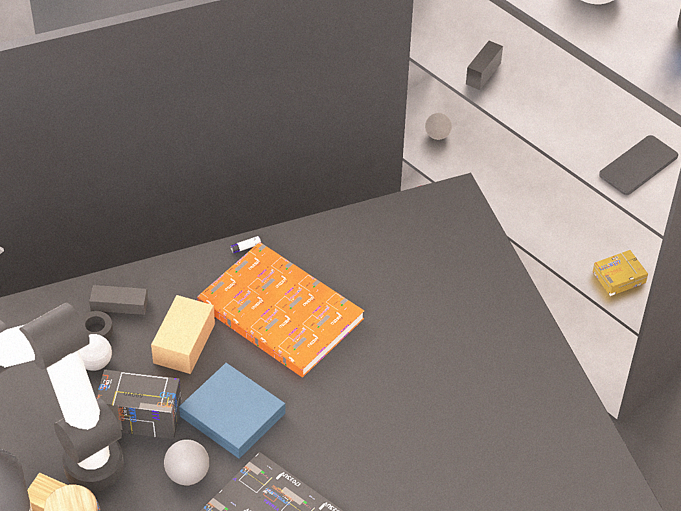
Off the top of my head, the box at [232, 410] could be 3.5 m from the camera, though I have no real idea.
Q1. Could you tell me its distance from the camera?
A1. Somewhere near 2.54 m.

